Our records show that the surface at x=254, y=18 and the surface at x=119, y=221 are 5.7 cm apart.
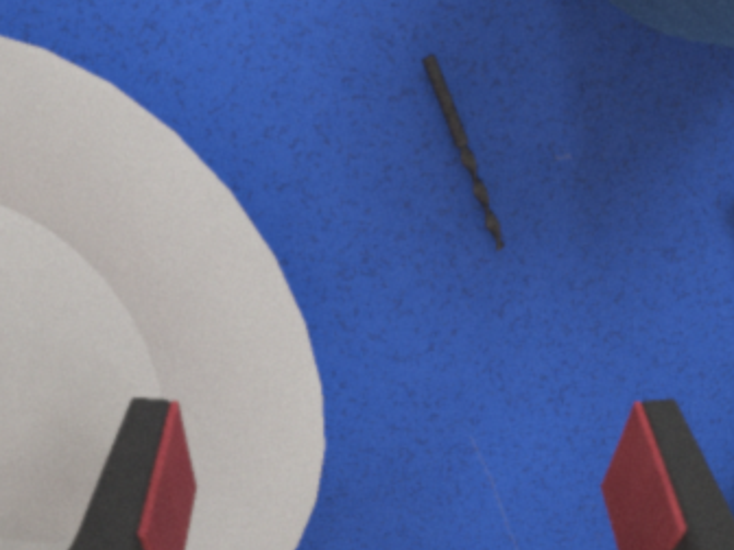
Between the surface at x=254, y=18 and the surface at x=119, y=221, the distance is 5.7 cm.
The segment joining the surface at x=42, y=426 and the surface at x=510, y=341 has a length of 13.3 cm.
